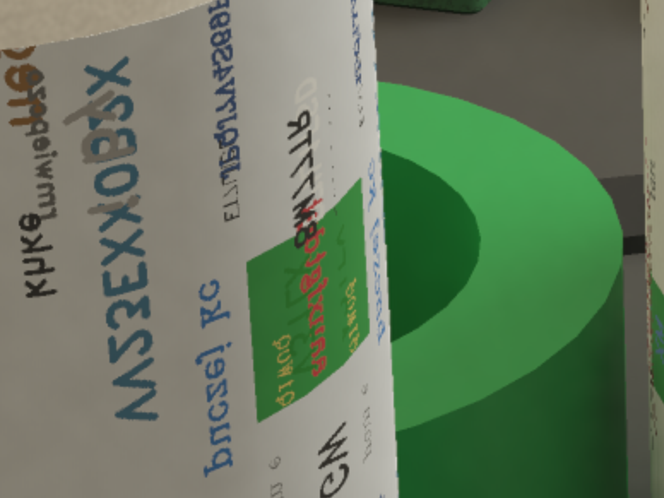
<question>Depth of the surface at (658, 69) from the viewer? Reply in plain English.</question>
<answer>Maybe 478 millimetres.</answer>
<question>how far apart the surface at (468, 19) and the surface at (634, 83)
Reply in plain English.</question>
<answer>41 millimetres or so.</answer>
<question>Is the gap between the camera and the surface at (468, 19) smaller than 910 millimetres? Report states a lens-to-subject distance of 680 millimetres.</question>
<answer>yes</answer>
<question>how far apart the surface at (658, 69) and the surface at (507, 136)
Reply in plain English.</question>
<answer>Straight line: 74 millimetres.</answer>
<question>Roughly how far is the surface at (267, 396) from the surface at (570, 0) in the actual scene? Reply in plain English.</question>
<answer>341 millimetres</answer>
